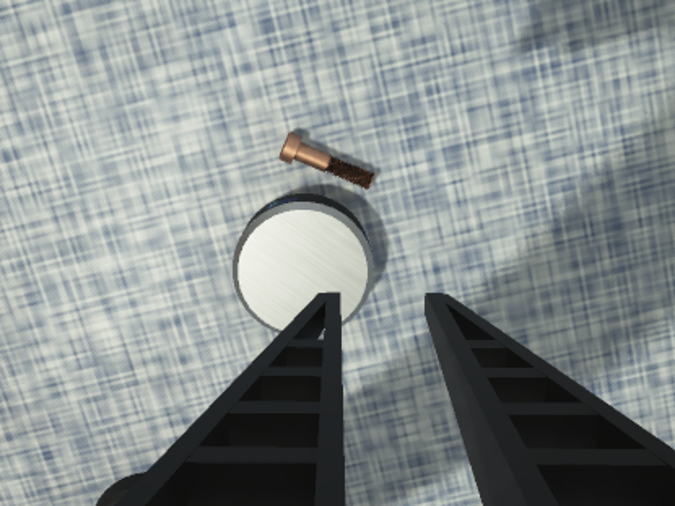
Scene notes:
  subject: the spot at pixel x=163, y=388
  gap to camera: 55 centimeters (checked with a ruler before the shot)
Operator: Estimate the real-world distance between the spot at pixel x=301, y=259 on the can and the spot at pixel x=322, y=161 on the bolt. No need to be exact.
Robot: 8 centimeters
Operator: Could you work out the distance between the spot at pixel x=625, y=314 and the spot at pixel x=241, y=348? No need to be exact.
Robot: 32 centimeters
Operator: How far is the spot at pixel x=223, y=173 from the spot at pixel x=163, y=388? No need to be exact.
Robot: 19 centimeters
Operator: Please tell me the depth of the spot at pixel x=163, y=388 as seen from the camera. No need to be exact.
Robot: 55 centimeters
